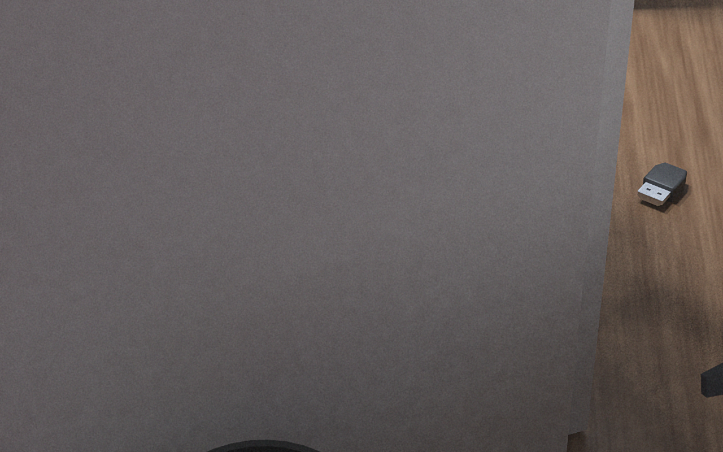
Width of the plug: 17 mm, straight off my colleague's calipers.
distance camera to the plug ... 679 mm.
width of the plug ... 17 mm.
